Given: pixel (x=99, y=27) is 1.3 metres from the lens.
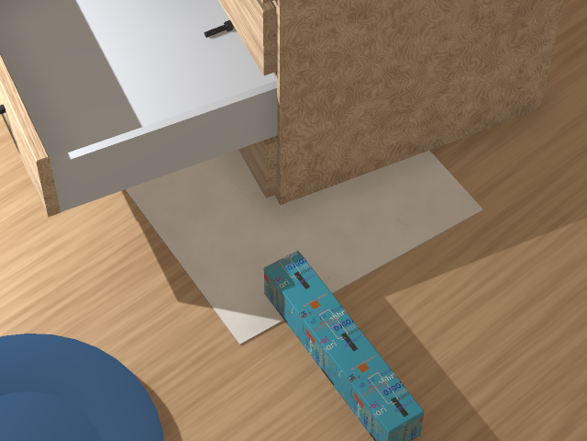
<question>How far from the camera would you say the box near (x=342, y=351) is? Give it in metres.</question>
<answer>~1.16 metres</answer>
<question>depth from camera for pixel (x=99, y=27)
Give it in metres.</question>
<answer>1.3 metres</answer>
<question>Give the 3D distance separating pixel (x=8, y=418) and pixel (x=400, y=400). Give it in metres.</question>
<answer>~0.31 metres</answer>
